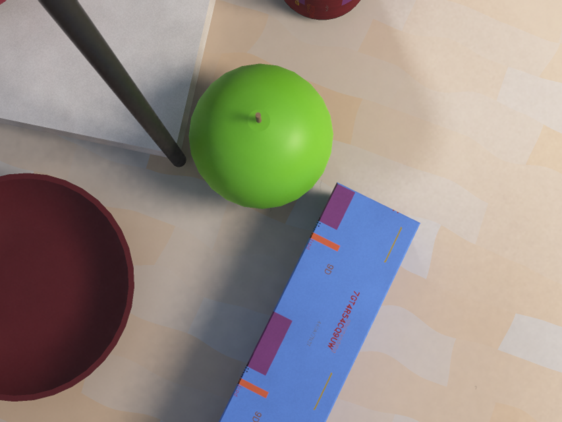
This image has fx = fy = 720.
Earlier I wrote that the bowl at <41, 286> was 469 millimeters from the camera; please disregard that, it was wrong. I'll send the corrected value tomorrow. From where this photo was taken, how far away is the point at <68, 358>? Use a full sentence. Measured from the camera, the point at <68, 358> is 383 millimeters away.
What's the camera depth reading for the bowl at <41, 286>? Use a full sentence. The depth of the bowl at <41, 286> is 395 millimeters.
